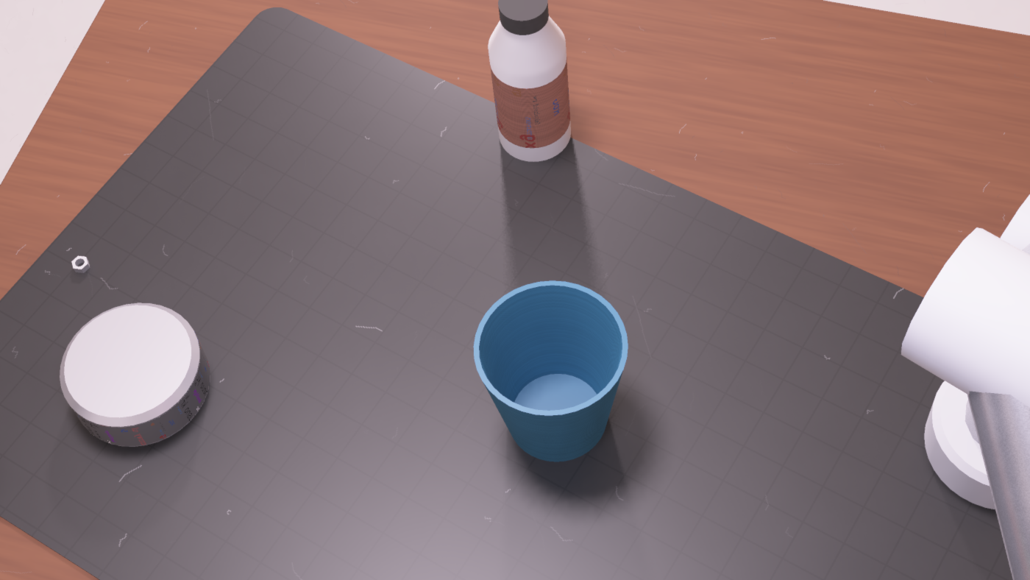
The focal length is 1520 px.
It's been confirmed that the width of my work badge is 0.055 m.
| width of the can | 0.084 m |
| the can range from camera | 0.907 m |
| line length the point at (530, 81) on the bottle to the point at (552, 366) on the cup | 0.177 m |
